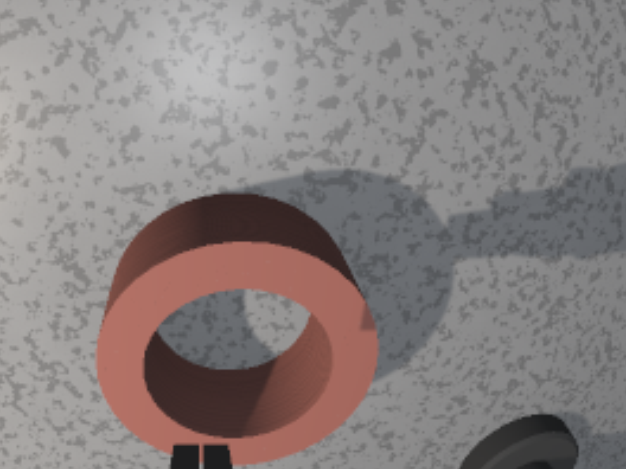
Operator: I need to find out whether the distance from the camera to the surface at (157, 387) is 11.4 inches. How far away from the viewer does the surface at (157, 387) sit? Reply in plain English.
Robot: 8.5 inches or so.
